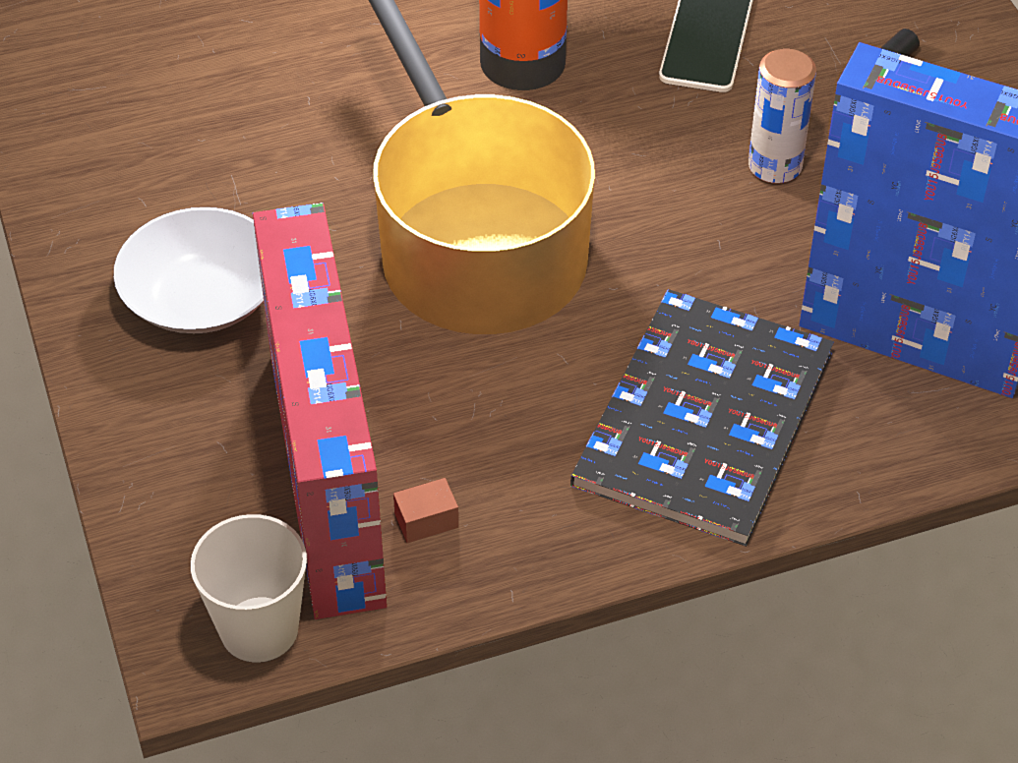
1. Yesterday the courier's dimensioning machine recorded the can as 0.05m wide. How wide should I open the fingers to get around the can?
0.05m.
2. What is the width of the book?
~0.16m.
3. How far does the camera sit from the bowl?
~1.98m.
